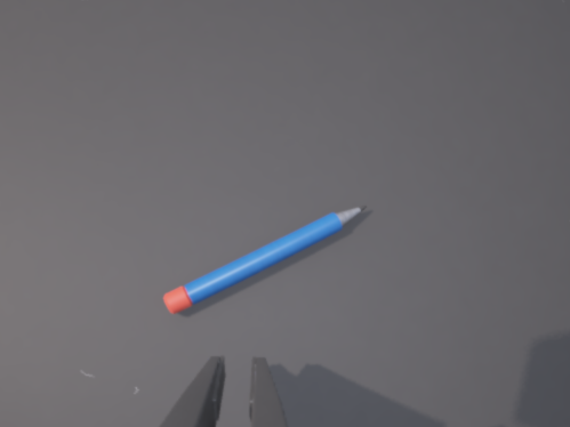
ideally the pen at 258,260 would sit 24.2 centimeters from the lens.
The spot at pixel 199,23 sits 21.6 centimeters from the camera.
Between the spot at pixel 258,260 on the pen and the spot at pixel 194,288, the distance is 2.7 centimeters.
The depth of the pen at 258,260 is 14.3 centimeters.
